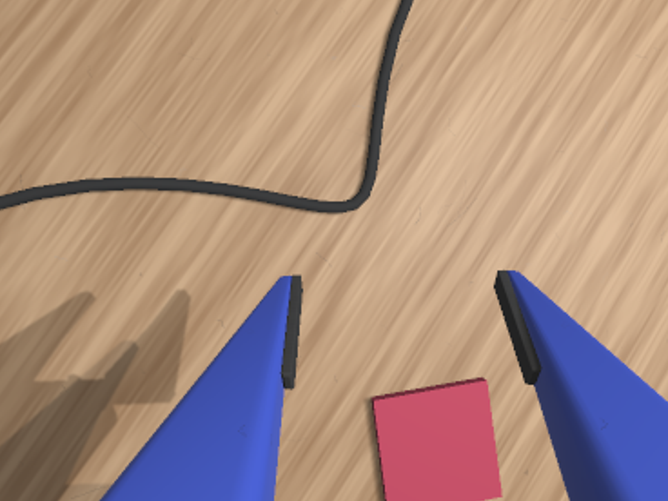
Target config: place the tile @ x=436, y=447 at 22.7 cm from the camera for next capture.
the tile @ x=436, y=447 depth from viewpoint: 26.6 cm.
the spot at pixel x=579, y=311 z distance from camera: 28.4 cm.
